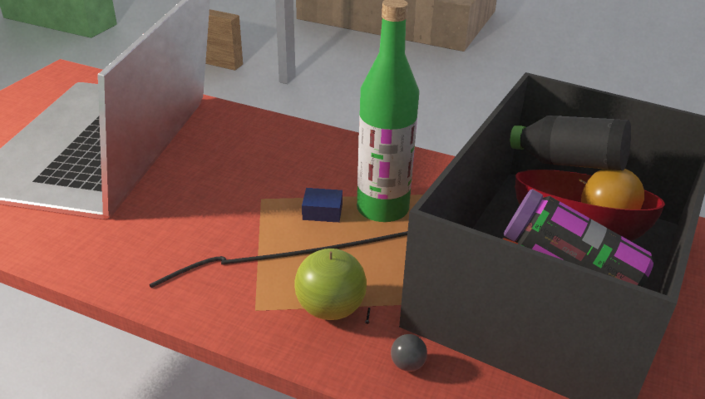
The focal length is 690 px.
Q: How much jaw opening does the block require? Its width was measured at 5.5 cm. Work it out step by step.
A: Physical size: about 5.5 cm (as stated)
No estimate is needed, so the answer is 5.5 cm.
